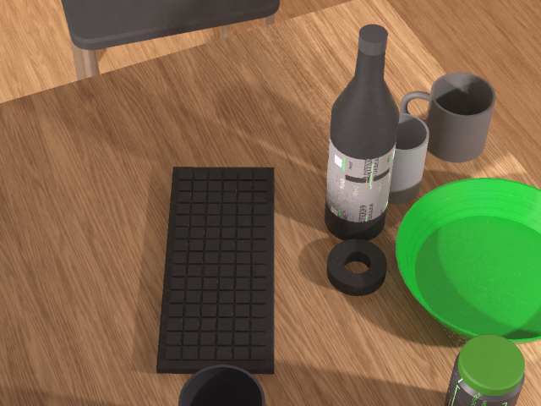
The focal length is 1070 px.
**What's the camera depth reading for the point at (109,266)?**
I'd say 1285mm.

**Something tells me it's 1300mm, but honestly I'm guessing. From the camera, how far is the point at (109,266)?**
Around 1285mm.

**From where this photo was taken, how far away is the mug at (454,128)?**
Its depth is about 1352mm.

